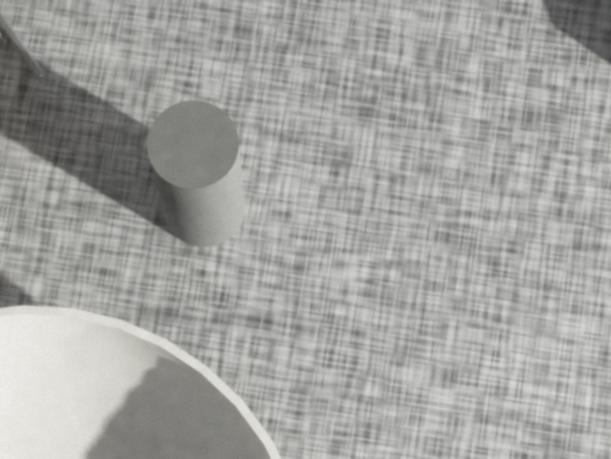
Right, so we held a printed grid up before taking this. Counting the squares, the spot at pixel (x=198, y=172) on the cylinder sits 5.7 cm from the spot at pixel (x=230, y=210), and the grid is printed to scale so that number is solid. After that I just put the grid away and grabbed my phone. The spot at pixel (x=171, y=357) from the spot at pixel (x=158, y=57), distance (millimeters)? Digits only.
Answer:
155
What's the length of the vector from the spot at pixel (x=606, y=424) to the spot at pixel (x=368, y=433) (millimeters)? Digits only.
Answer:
100
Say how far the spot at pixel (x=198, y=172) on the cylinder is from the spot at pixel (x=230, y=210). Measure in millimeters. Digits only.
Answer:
57
